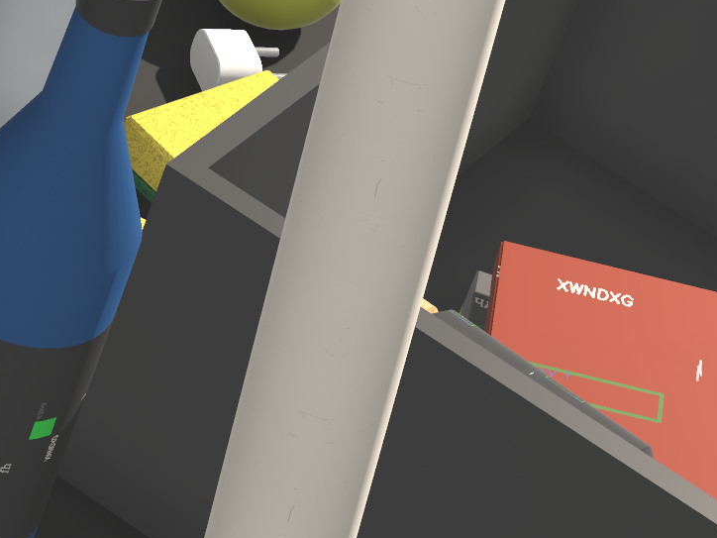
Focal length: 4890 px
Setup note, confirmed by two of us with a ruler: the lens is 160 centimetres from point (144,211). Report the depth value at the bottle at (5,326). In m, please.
1.35
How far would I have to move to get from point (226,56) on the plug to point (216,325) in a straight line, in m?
0.24
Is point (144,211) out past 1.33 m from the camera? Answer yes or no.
Yes.
